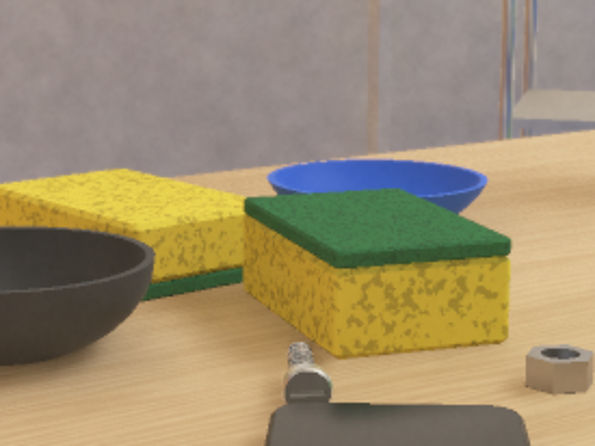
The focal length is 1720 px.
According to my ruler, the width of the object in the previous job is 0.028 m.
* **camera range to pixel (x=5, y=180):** 3.812 m
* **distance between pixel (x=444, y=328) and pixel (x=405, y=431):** 0.11 m
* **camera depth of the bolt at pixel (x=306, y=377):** 0.496 m
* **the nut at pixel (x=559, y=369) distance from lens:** 0.519 m
